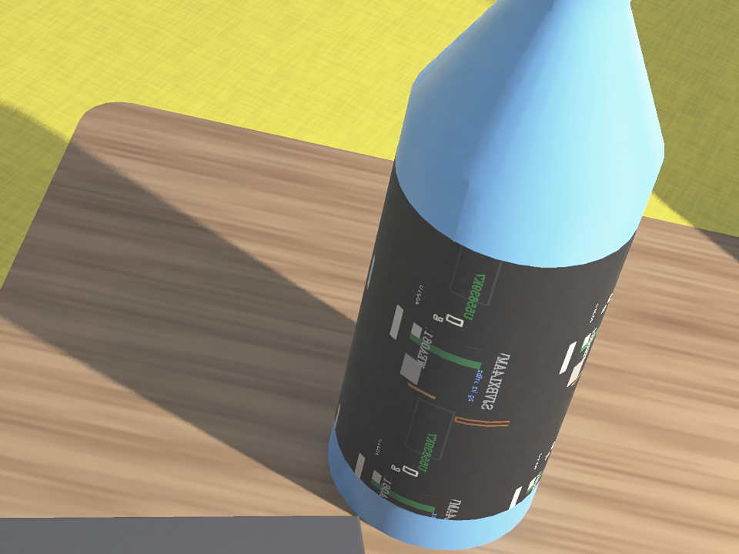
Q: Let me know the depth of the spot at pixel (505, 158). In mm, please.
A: 373 mm.
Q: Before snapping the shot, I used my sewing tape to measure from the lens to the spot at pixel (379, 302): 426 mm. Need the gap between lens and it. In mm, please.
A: 426 mm.
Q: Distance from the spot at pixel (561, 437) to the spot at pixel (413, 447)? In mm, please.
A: 87 mm.
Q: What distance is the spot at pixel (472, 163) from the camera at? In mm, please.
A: 376 mm.
